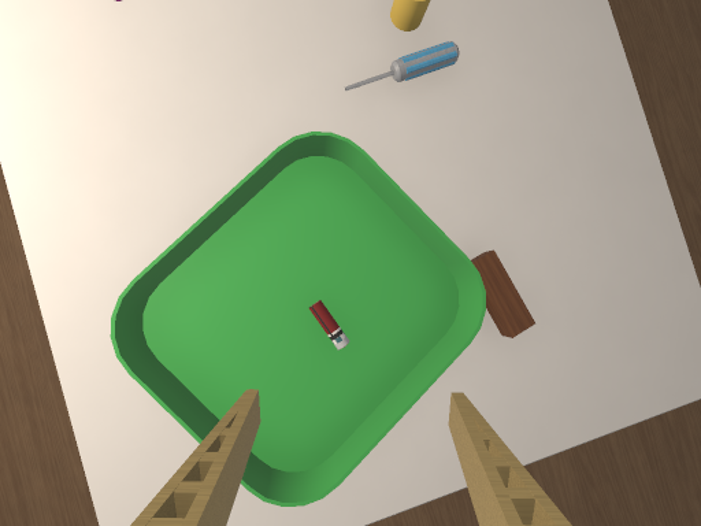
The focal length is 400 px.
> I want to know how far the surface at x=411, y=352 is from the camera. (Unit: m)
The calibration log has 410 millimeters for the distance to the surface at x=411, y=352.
0.41 m.
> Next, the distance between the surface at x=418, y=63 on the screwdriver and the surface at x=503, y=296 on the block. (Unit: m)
Roughly 0.251 m.
